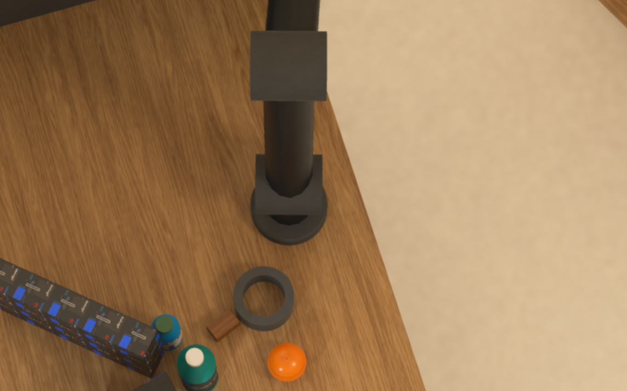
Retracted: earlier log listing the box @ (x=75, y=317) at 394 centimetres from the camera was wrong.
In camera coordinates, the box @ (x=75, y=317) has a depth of 304 centimetres.
